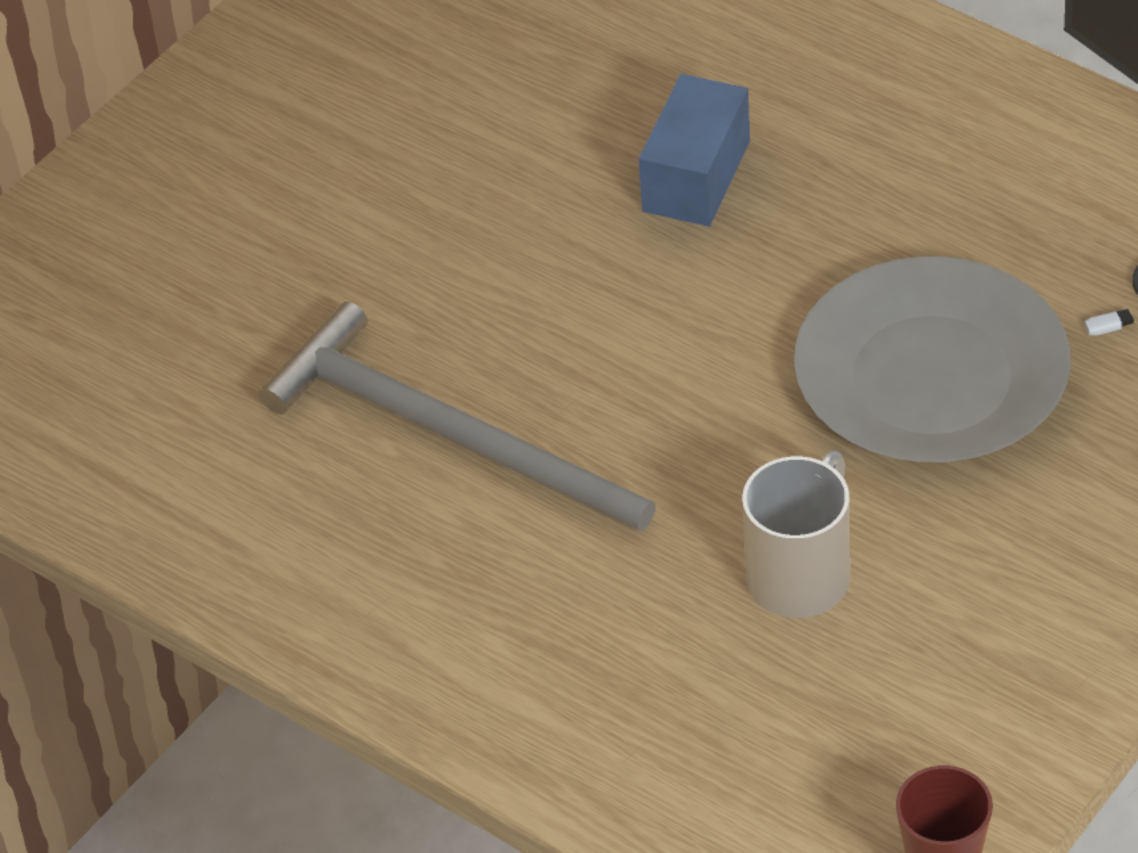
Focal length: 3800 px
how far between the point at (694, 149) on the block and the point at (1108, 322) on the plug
1.2 ft.

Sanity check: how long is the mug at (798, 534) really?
0.4 ft.

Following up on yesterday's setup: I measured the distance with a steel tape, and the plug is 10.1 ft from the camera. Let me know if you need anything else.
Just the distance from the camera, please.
10.1 ft.

